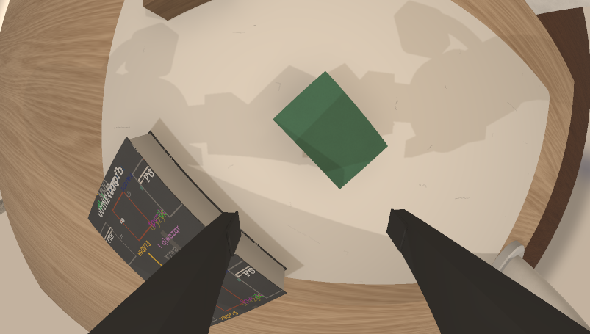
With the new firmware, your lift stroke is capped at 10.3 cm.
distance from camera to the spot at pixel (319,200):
17.9 cm
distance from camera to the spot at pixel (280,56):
14.5 cm
